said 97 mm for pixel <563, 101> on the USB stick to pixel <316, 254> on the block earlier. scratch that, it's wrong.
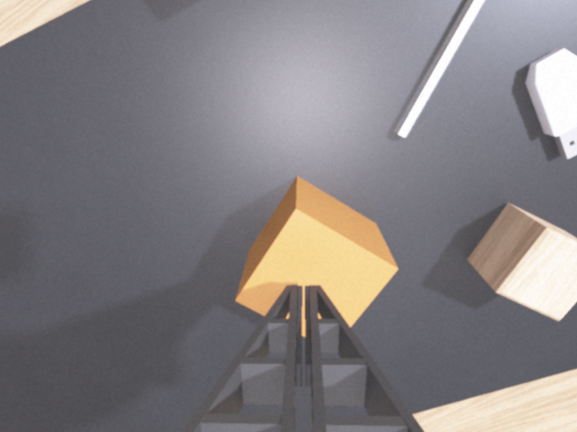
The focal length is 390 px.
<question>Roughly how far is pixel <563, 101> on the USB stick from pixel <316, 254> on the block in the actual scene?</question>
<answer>111 mm</answer>
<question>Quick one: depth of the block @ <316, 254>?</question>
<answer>133 mm</answer>
